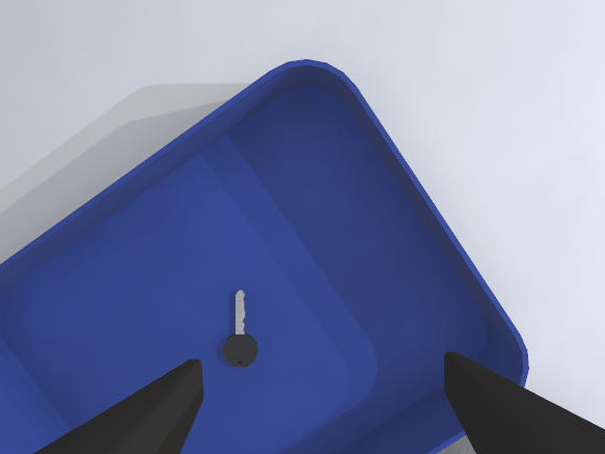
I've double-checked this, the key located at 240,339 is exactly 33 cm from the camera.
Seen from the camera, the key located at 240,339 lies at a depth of 33 cm.
